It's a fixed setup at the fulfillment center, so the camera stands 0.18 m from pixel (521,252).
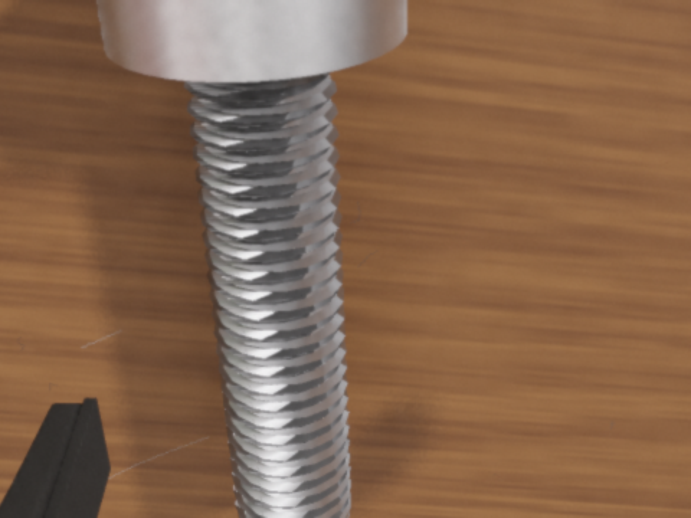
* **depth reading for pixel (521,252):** 0.18 m
